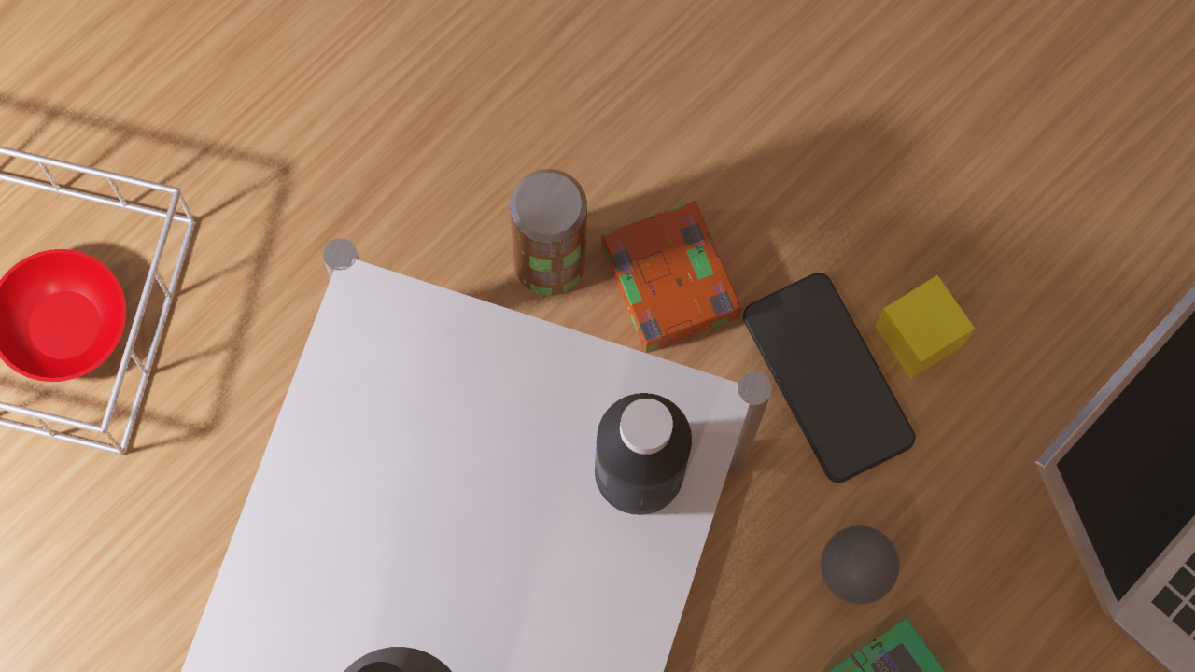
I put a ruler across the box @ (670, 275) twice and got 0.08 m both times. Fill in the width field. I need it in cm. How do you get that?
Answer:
True size = 8.0 cm (given)
So the width is 8.0 cm.
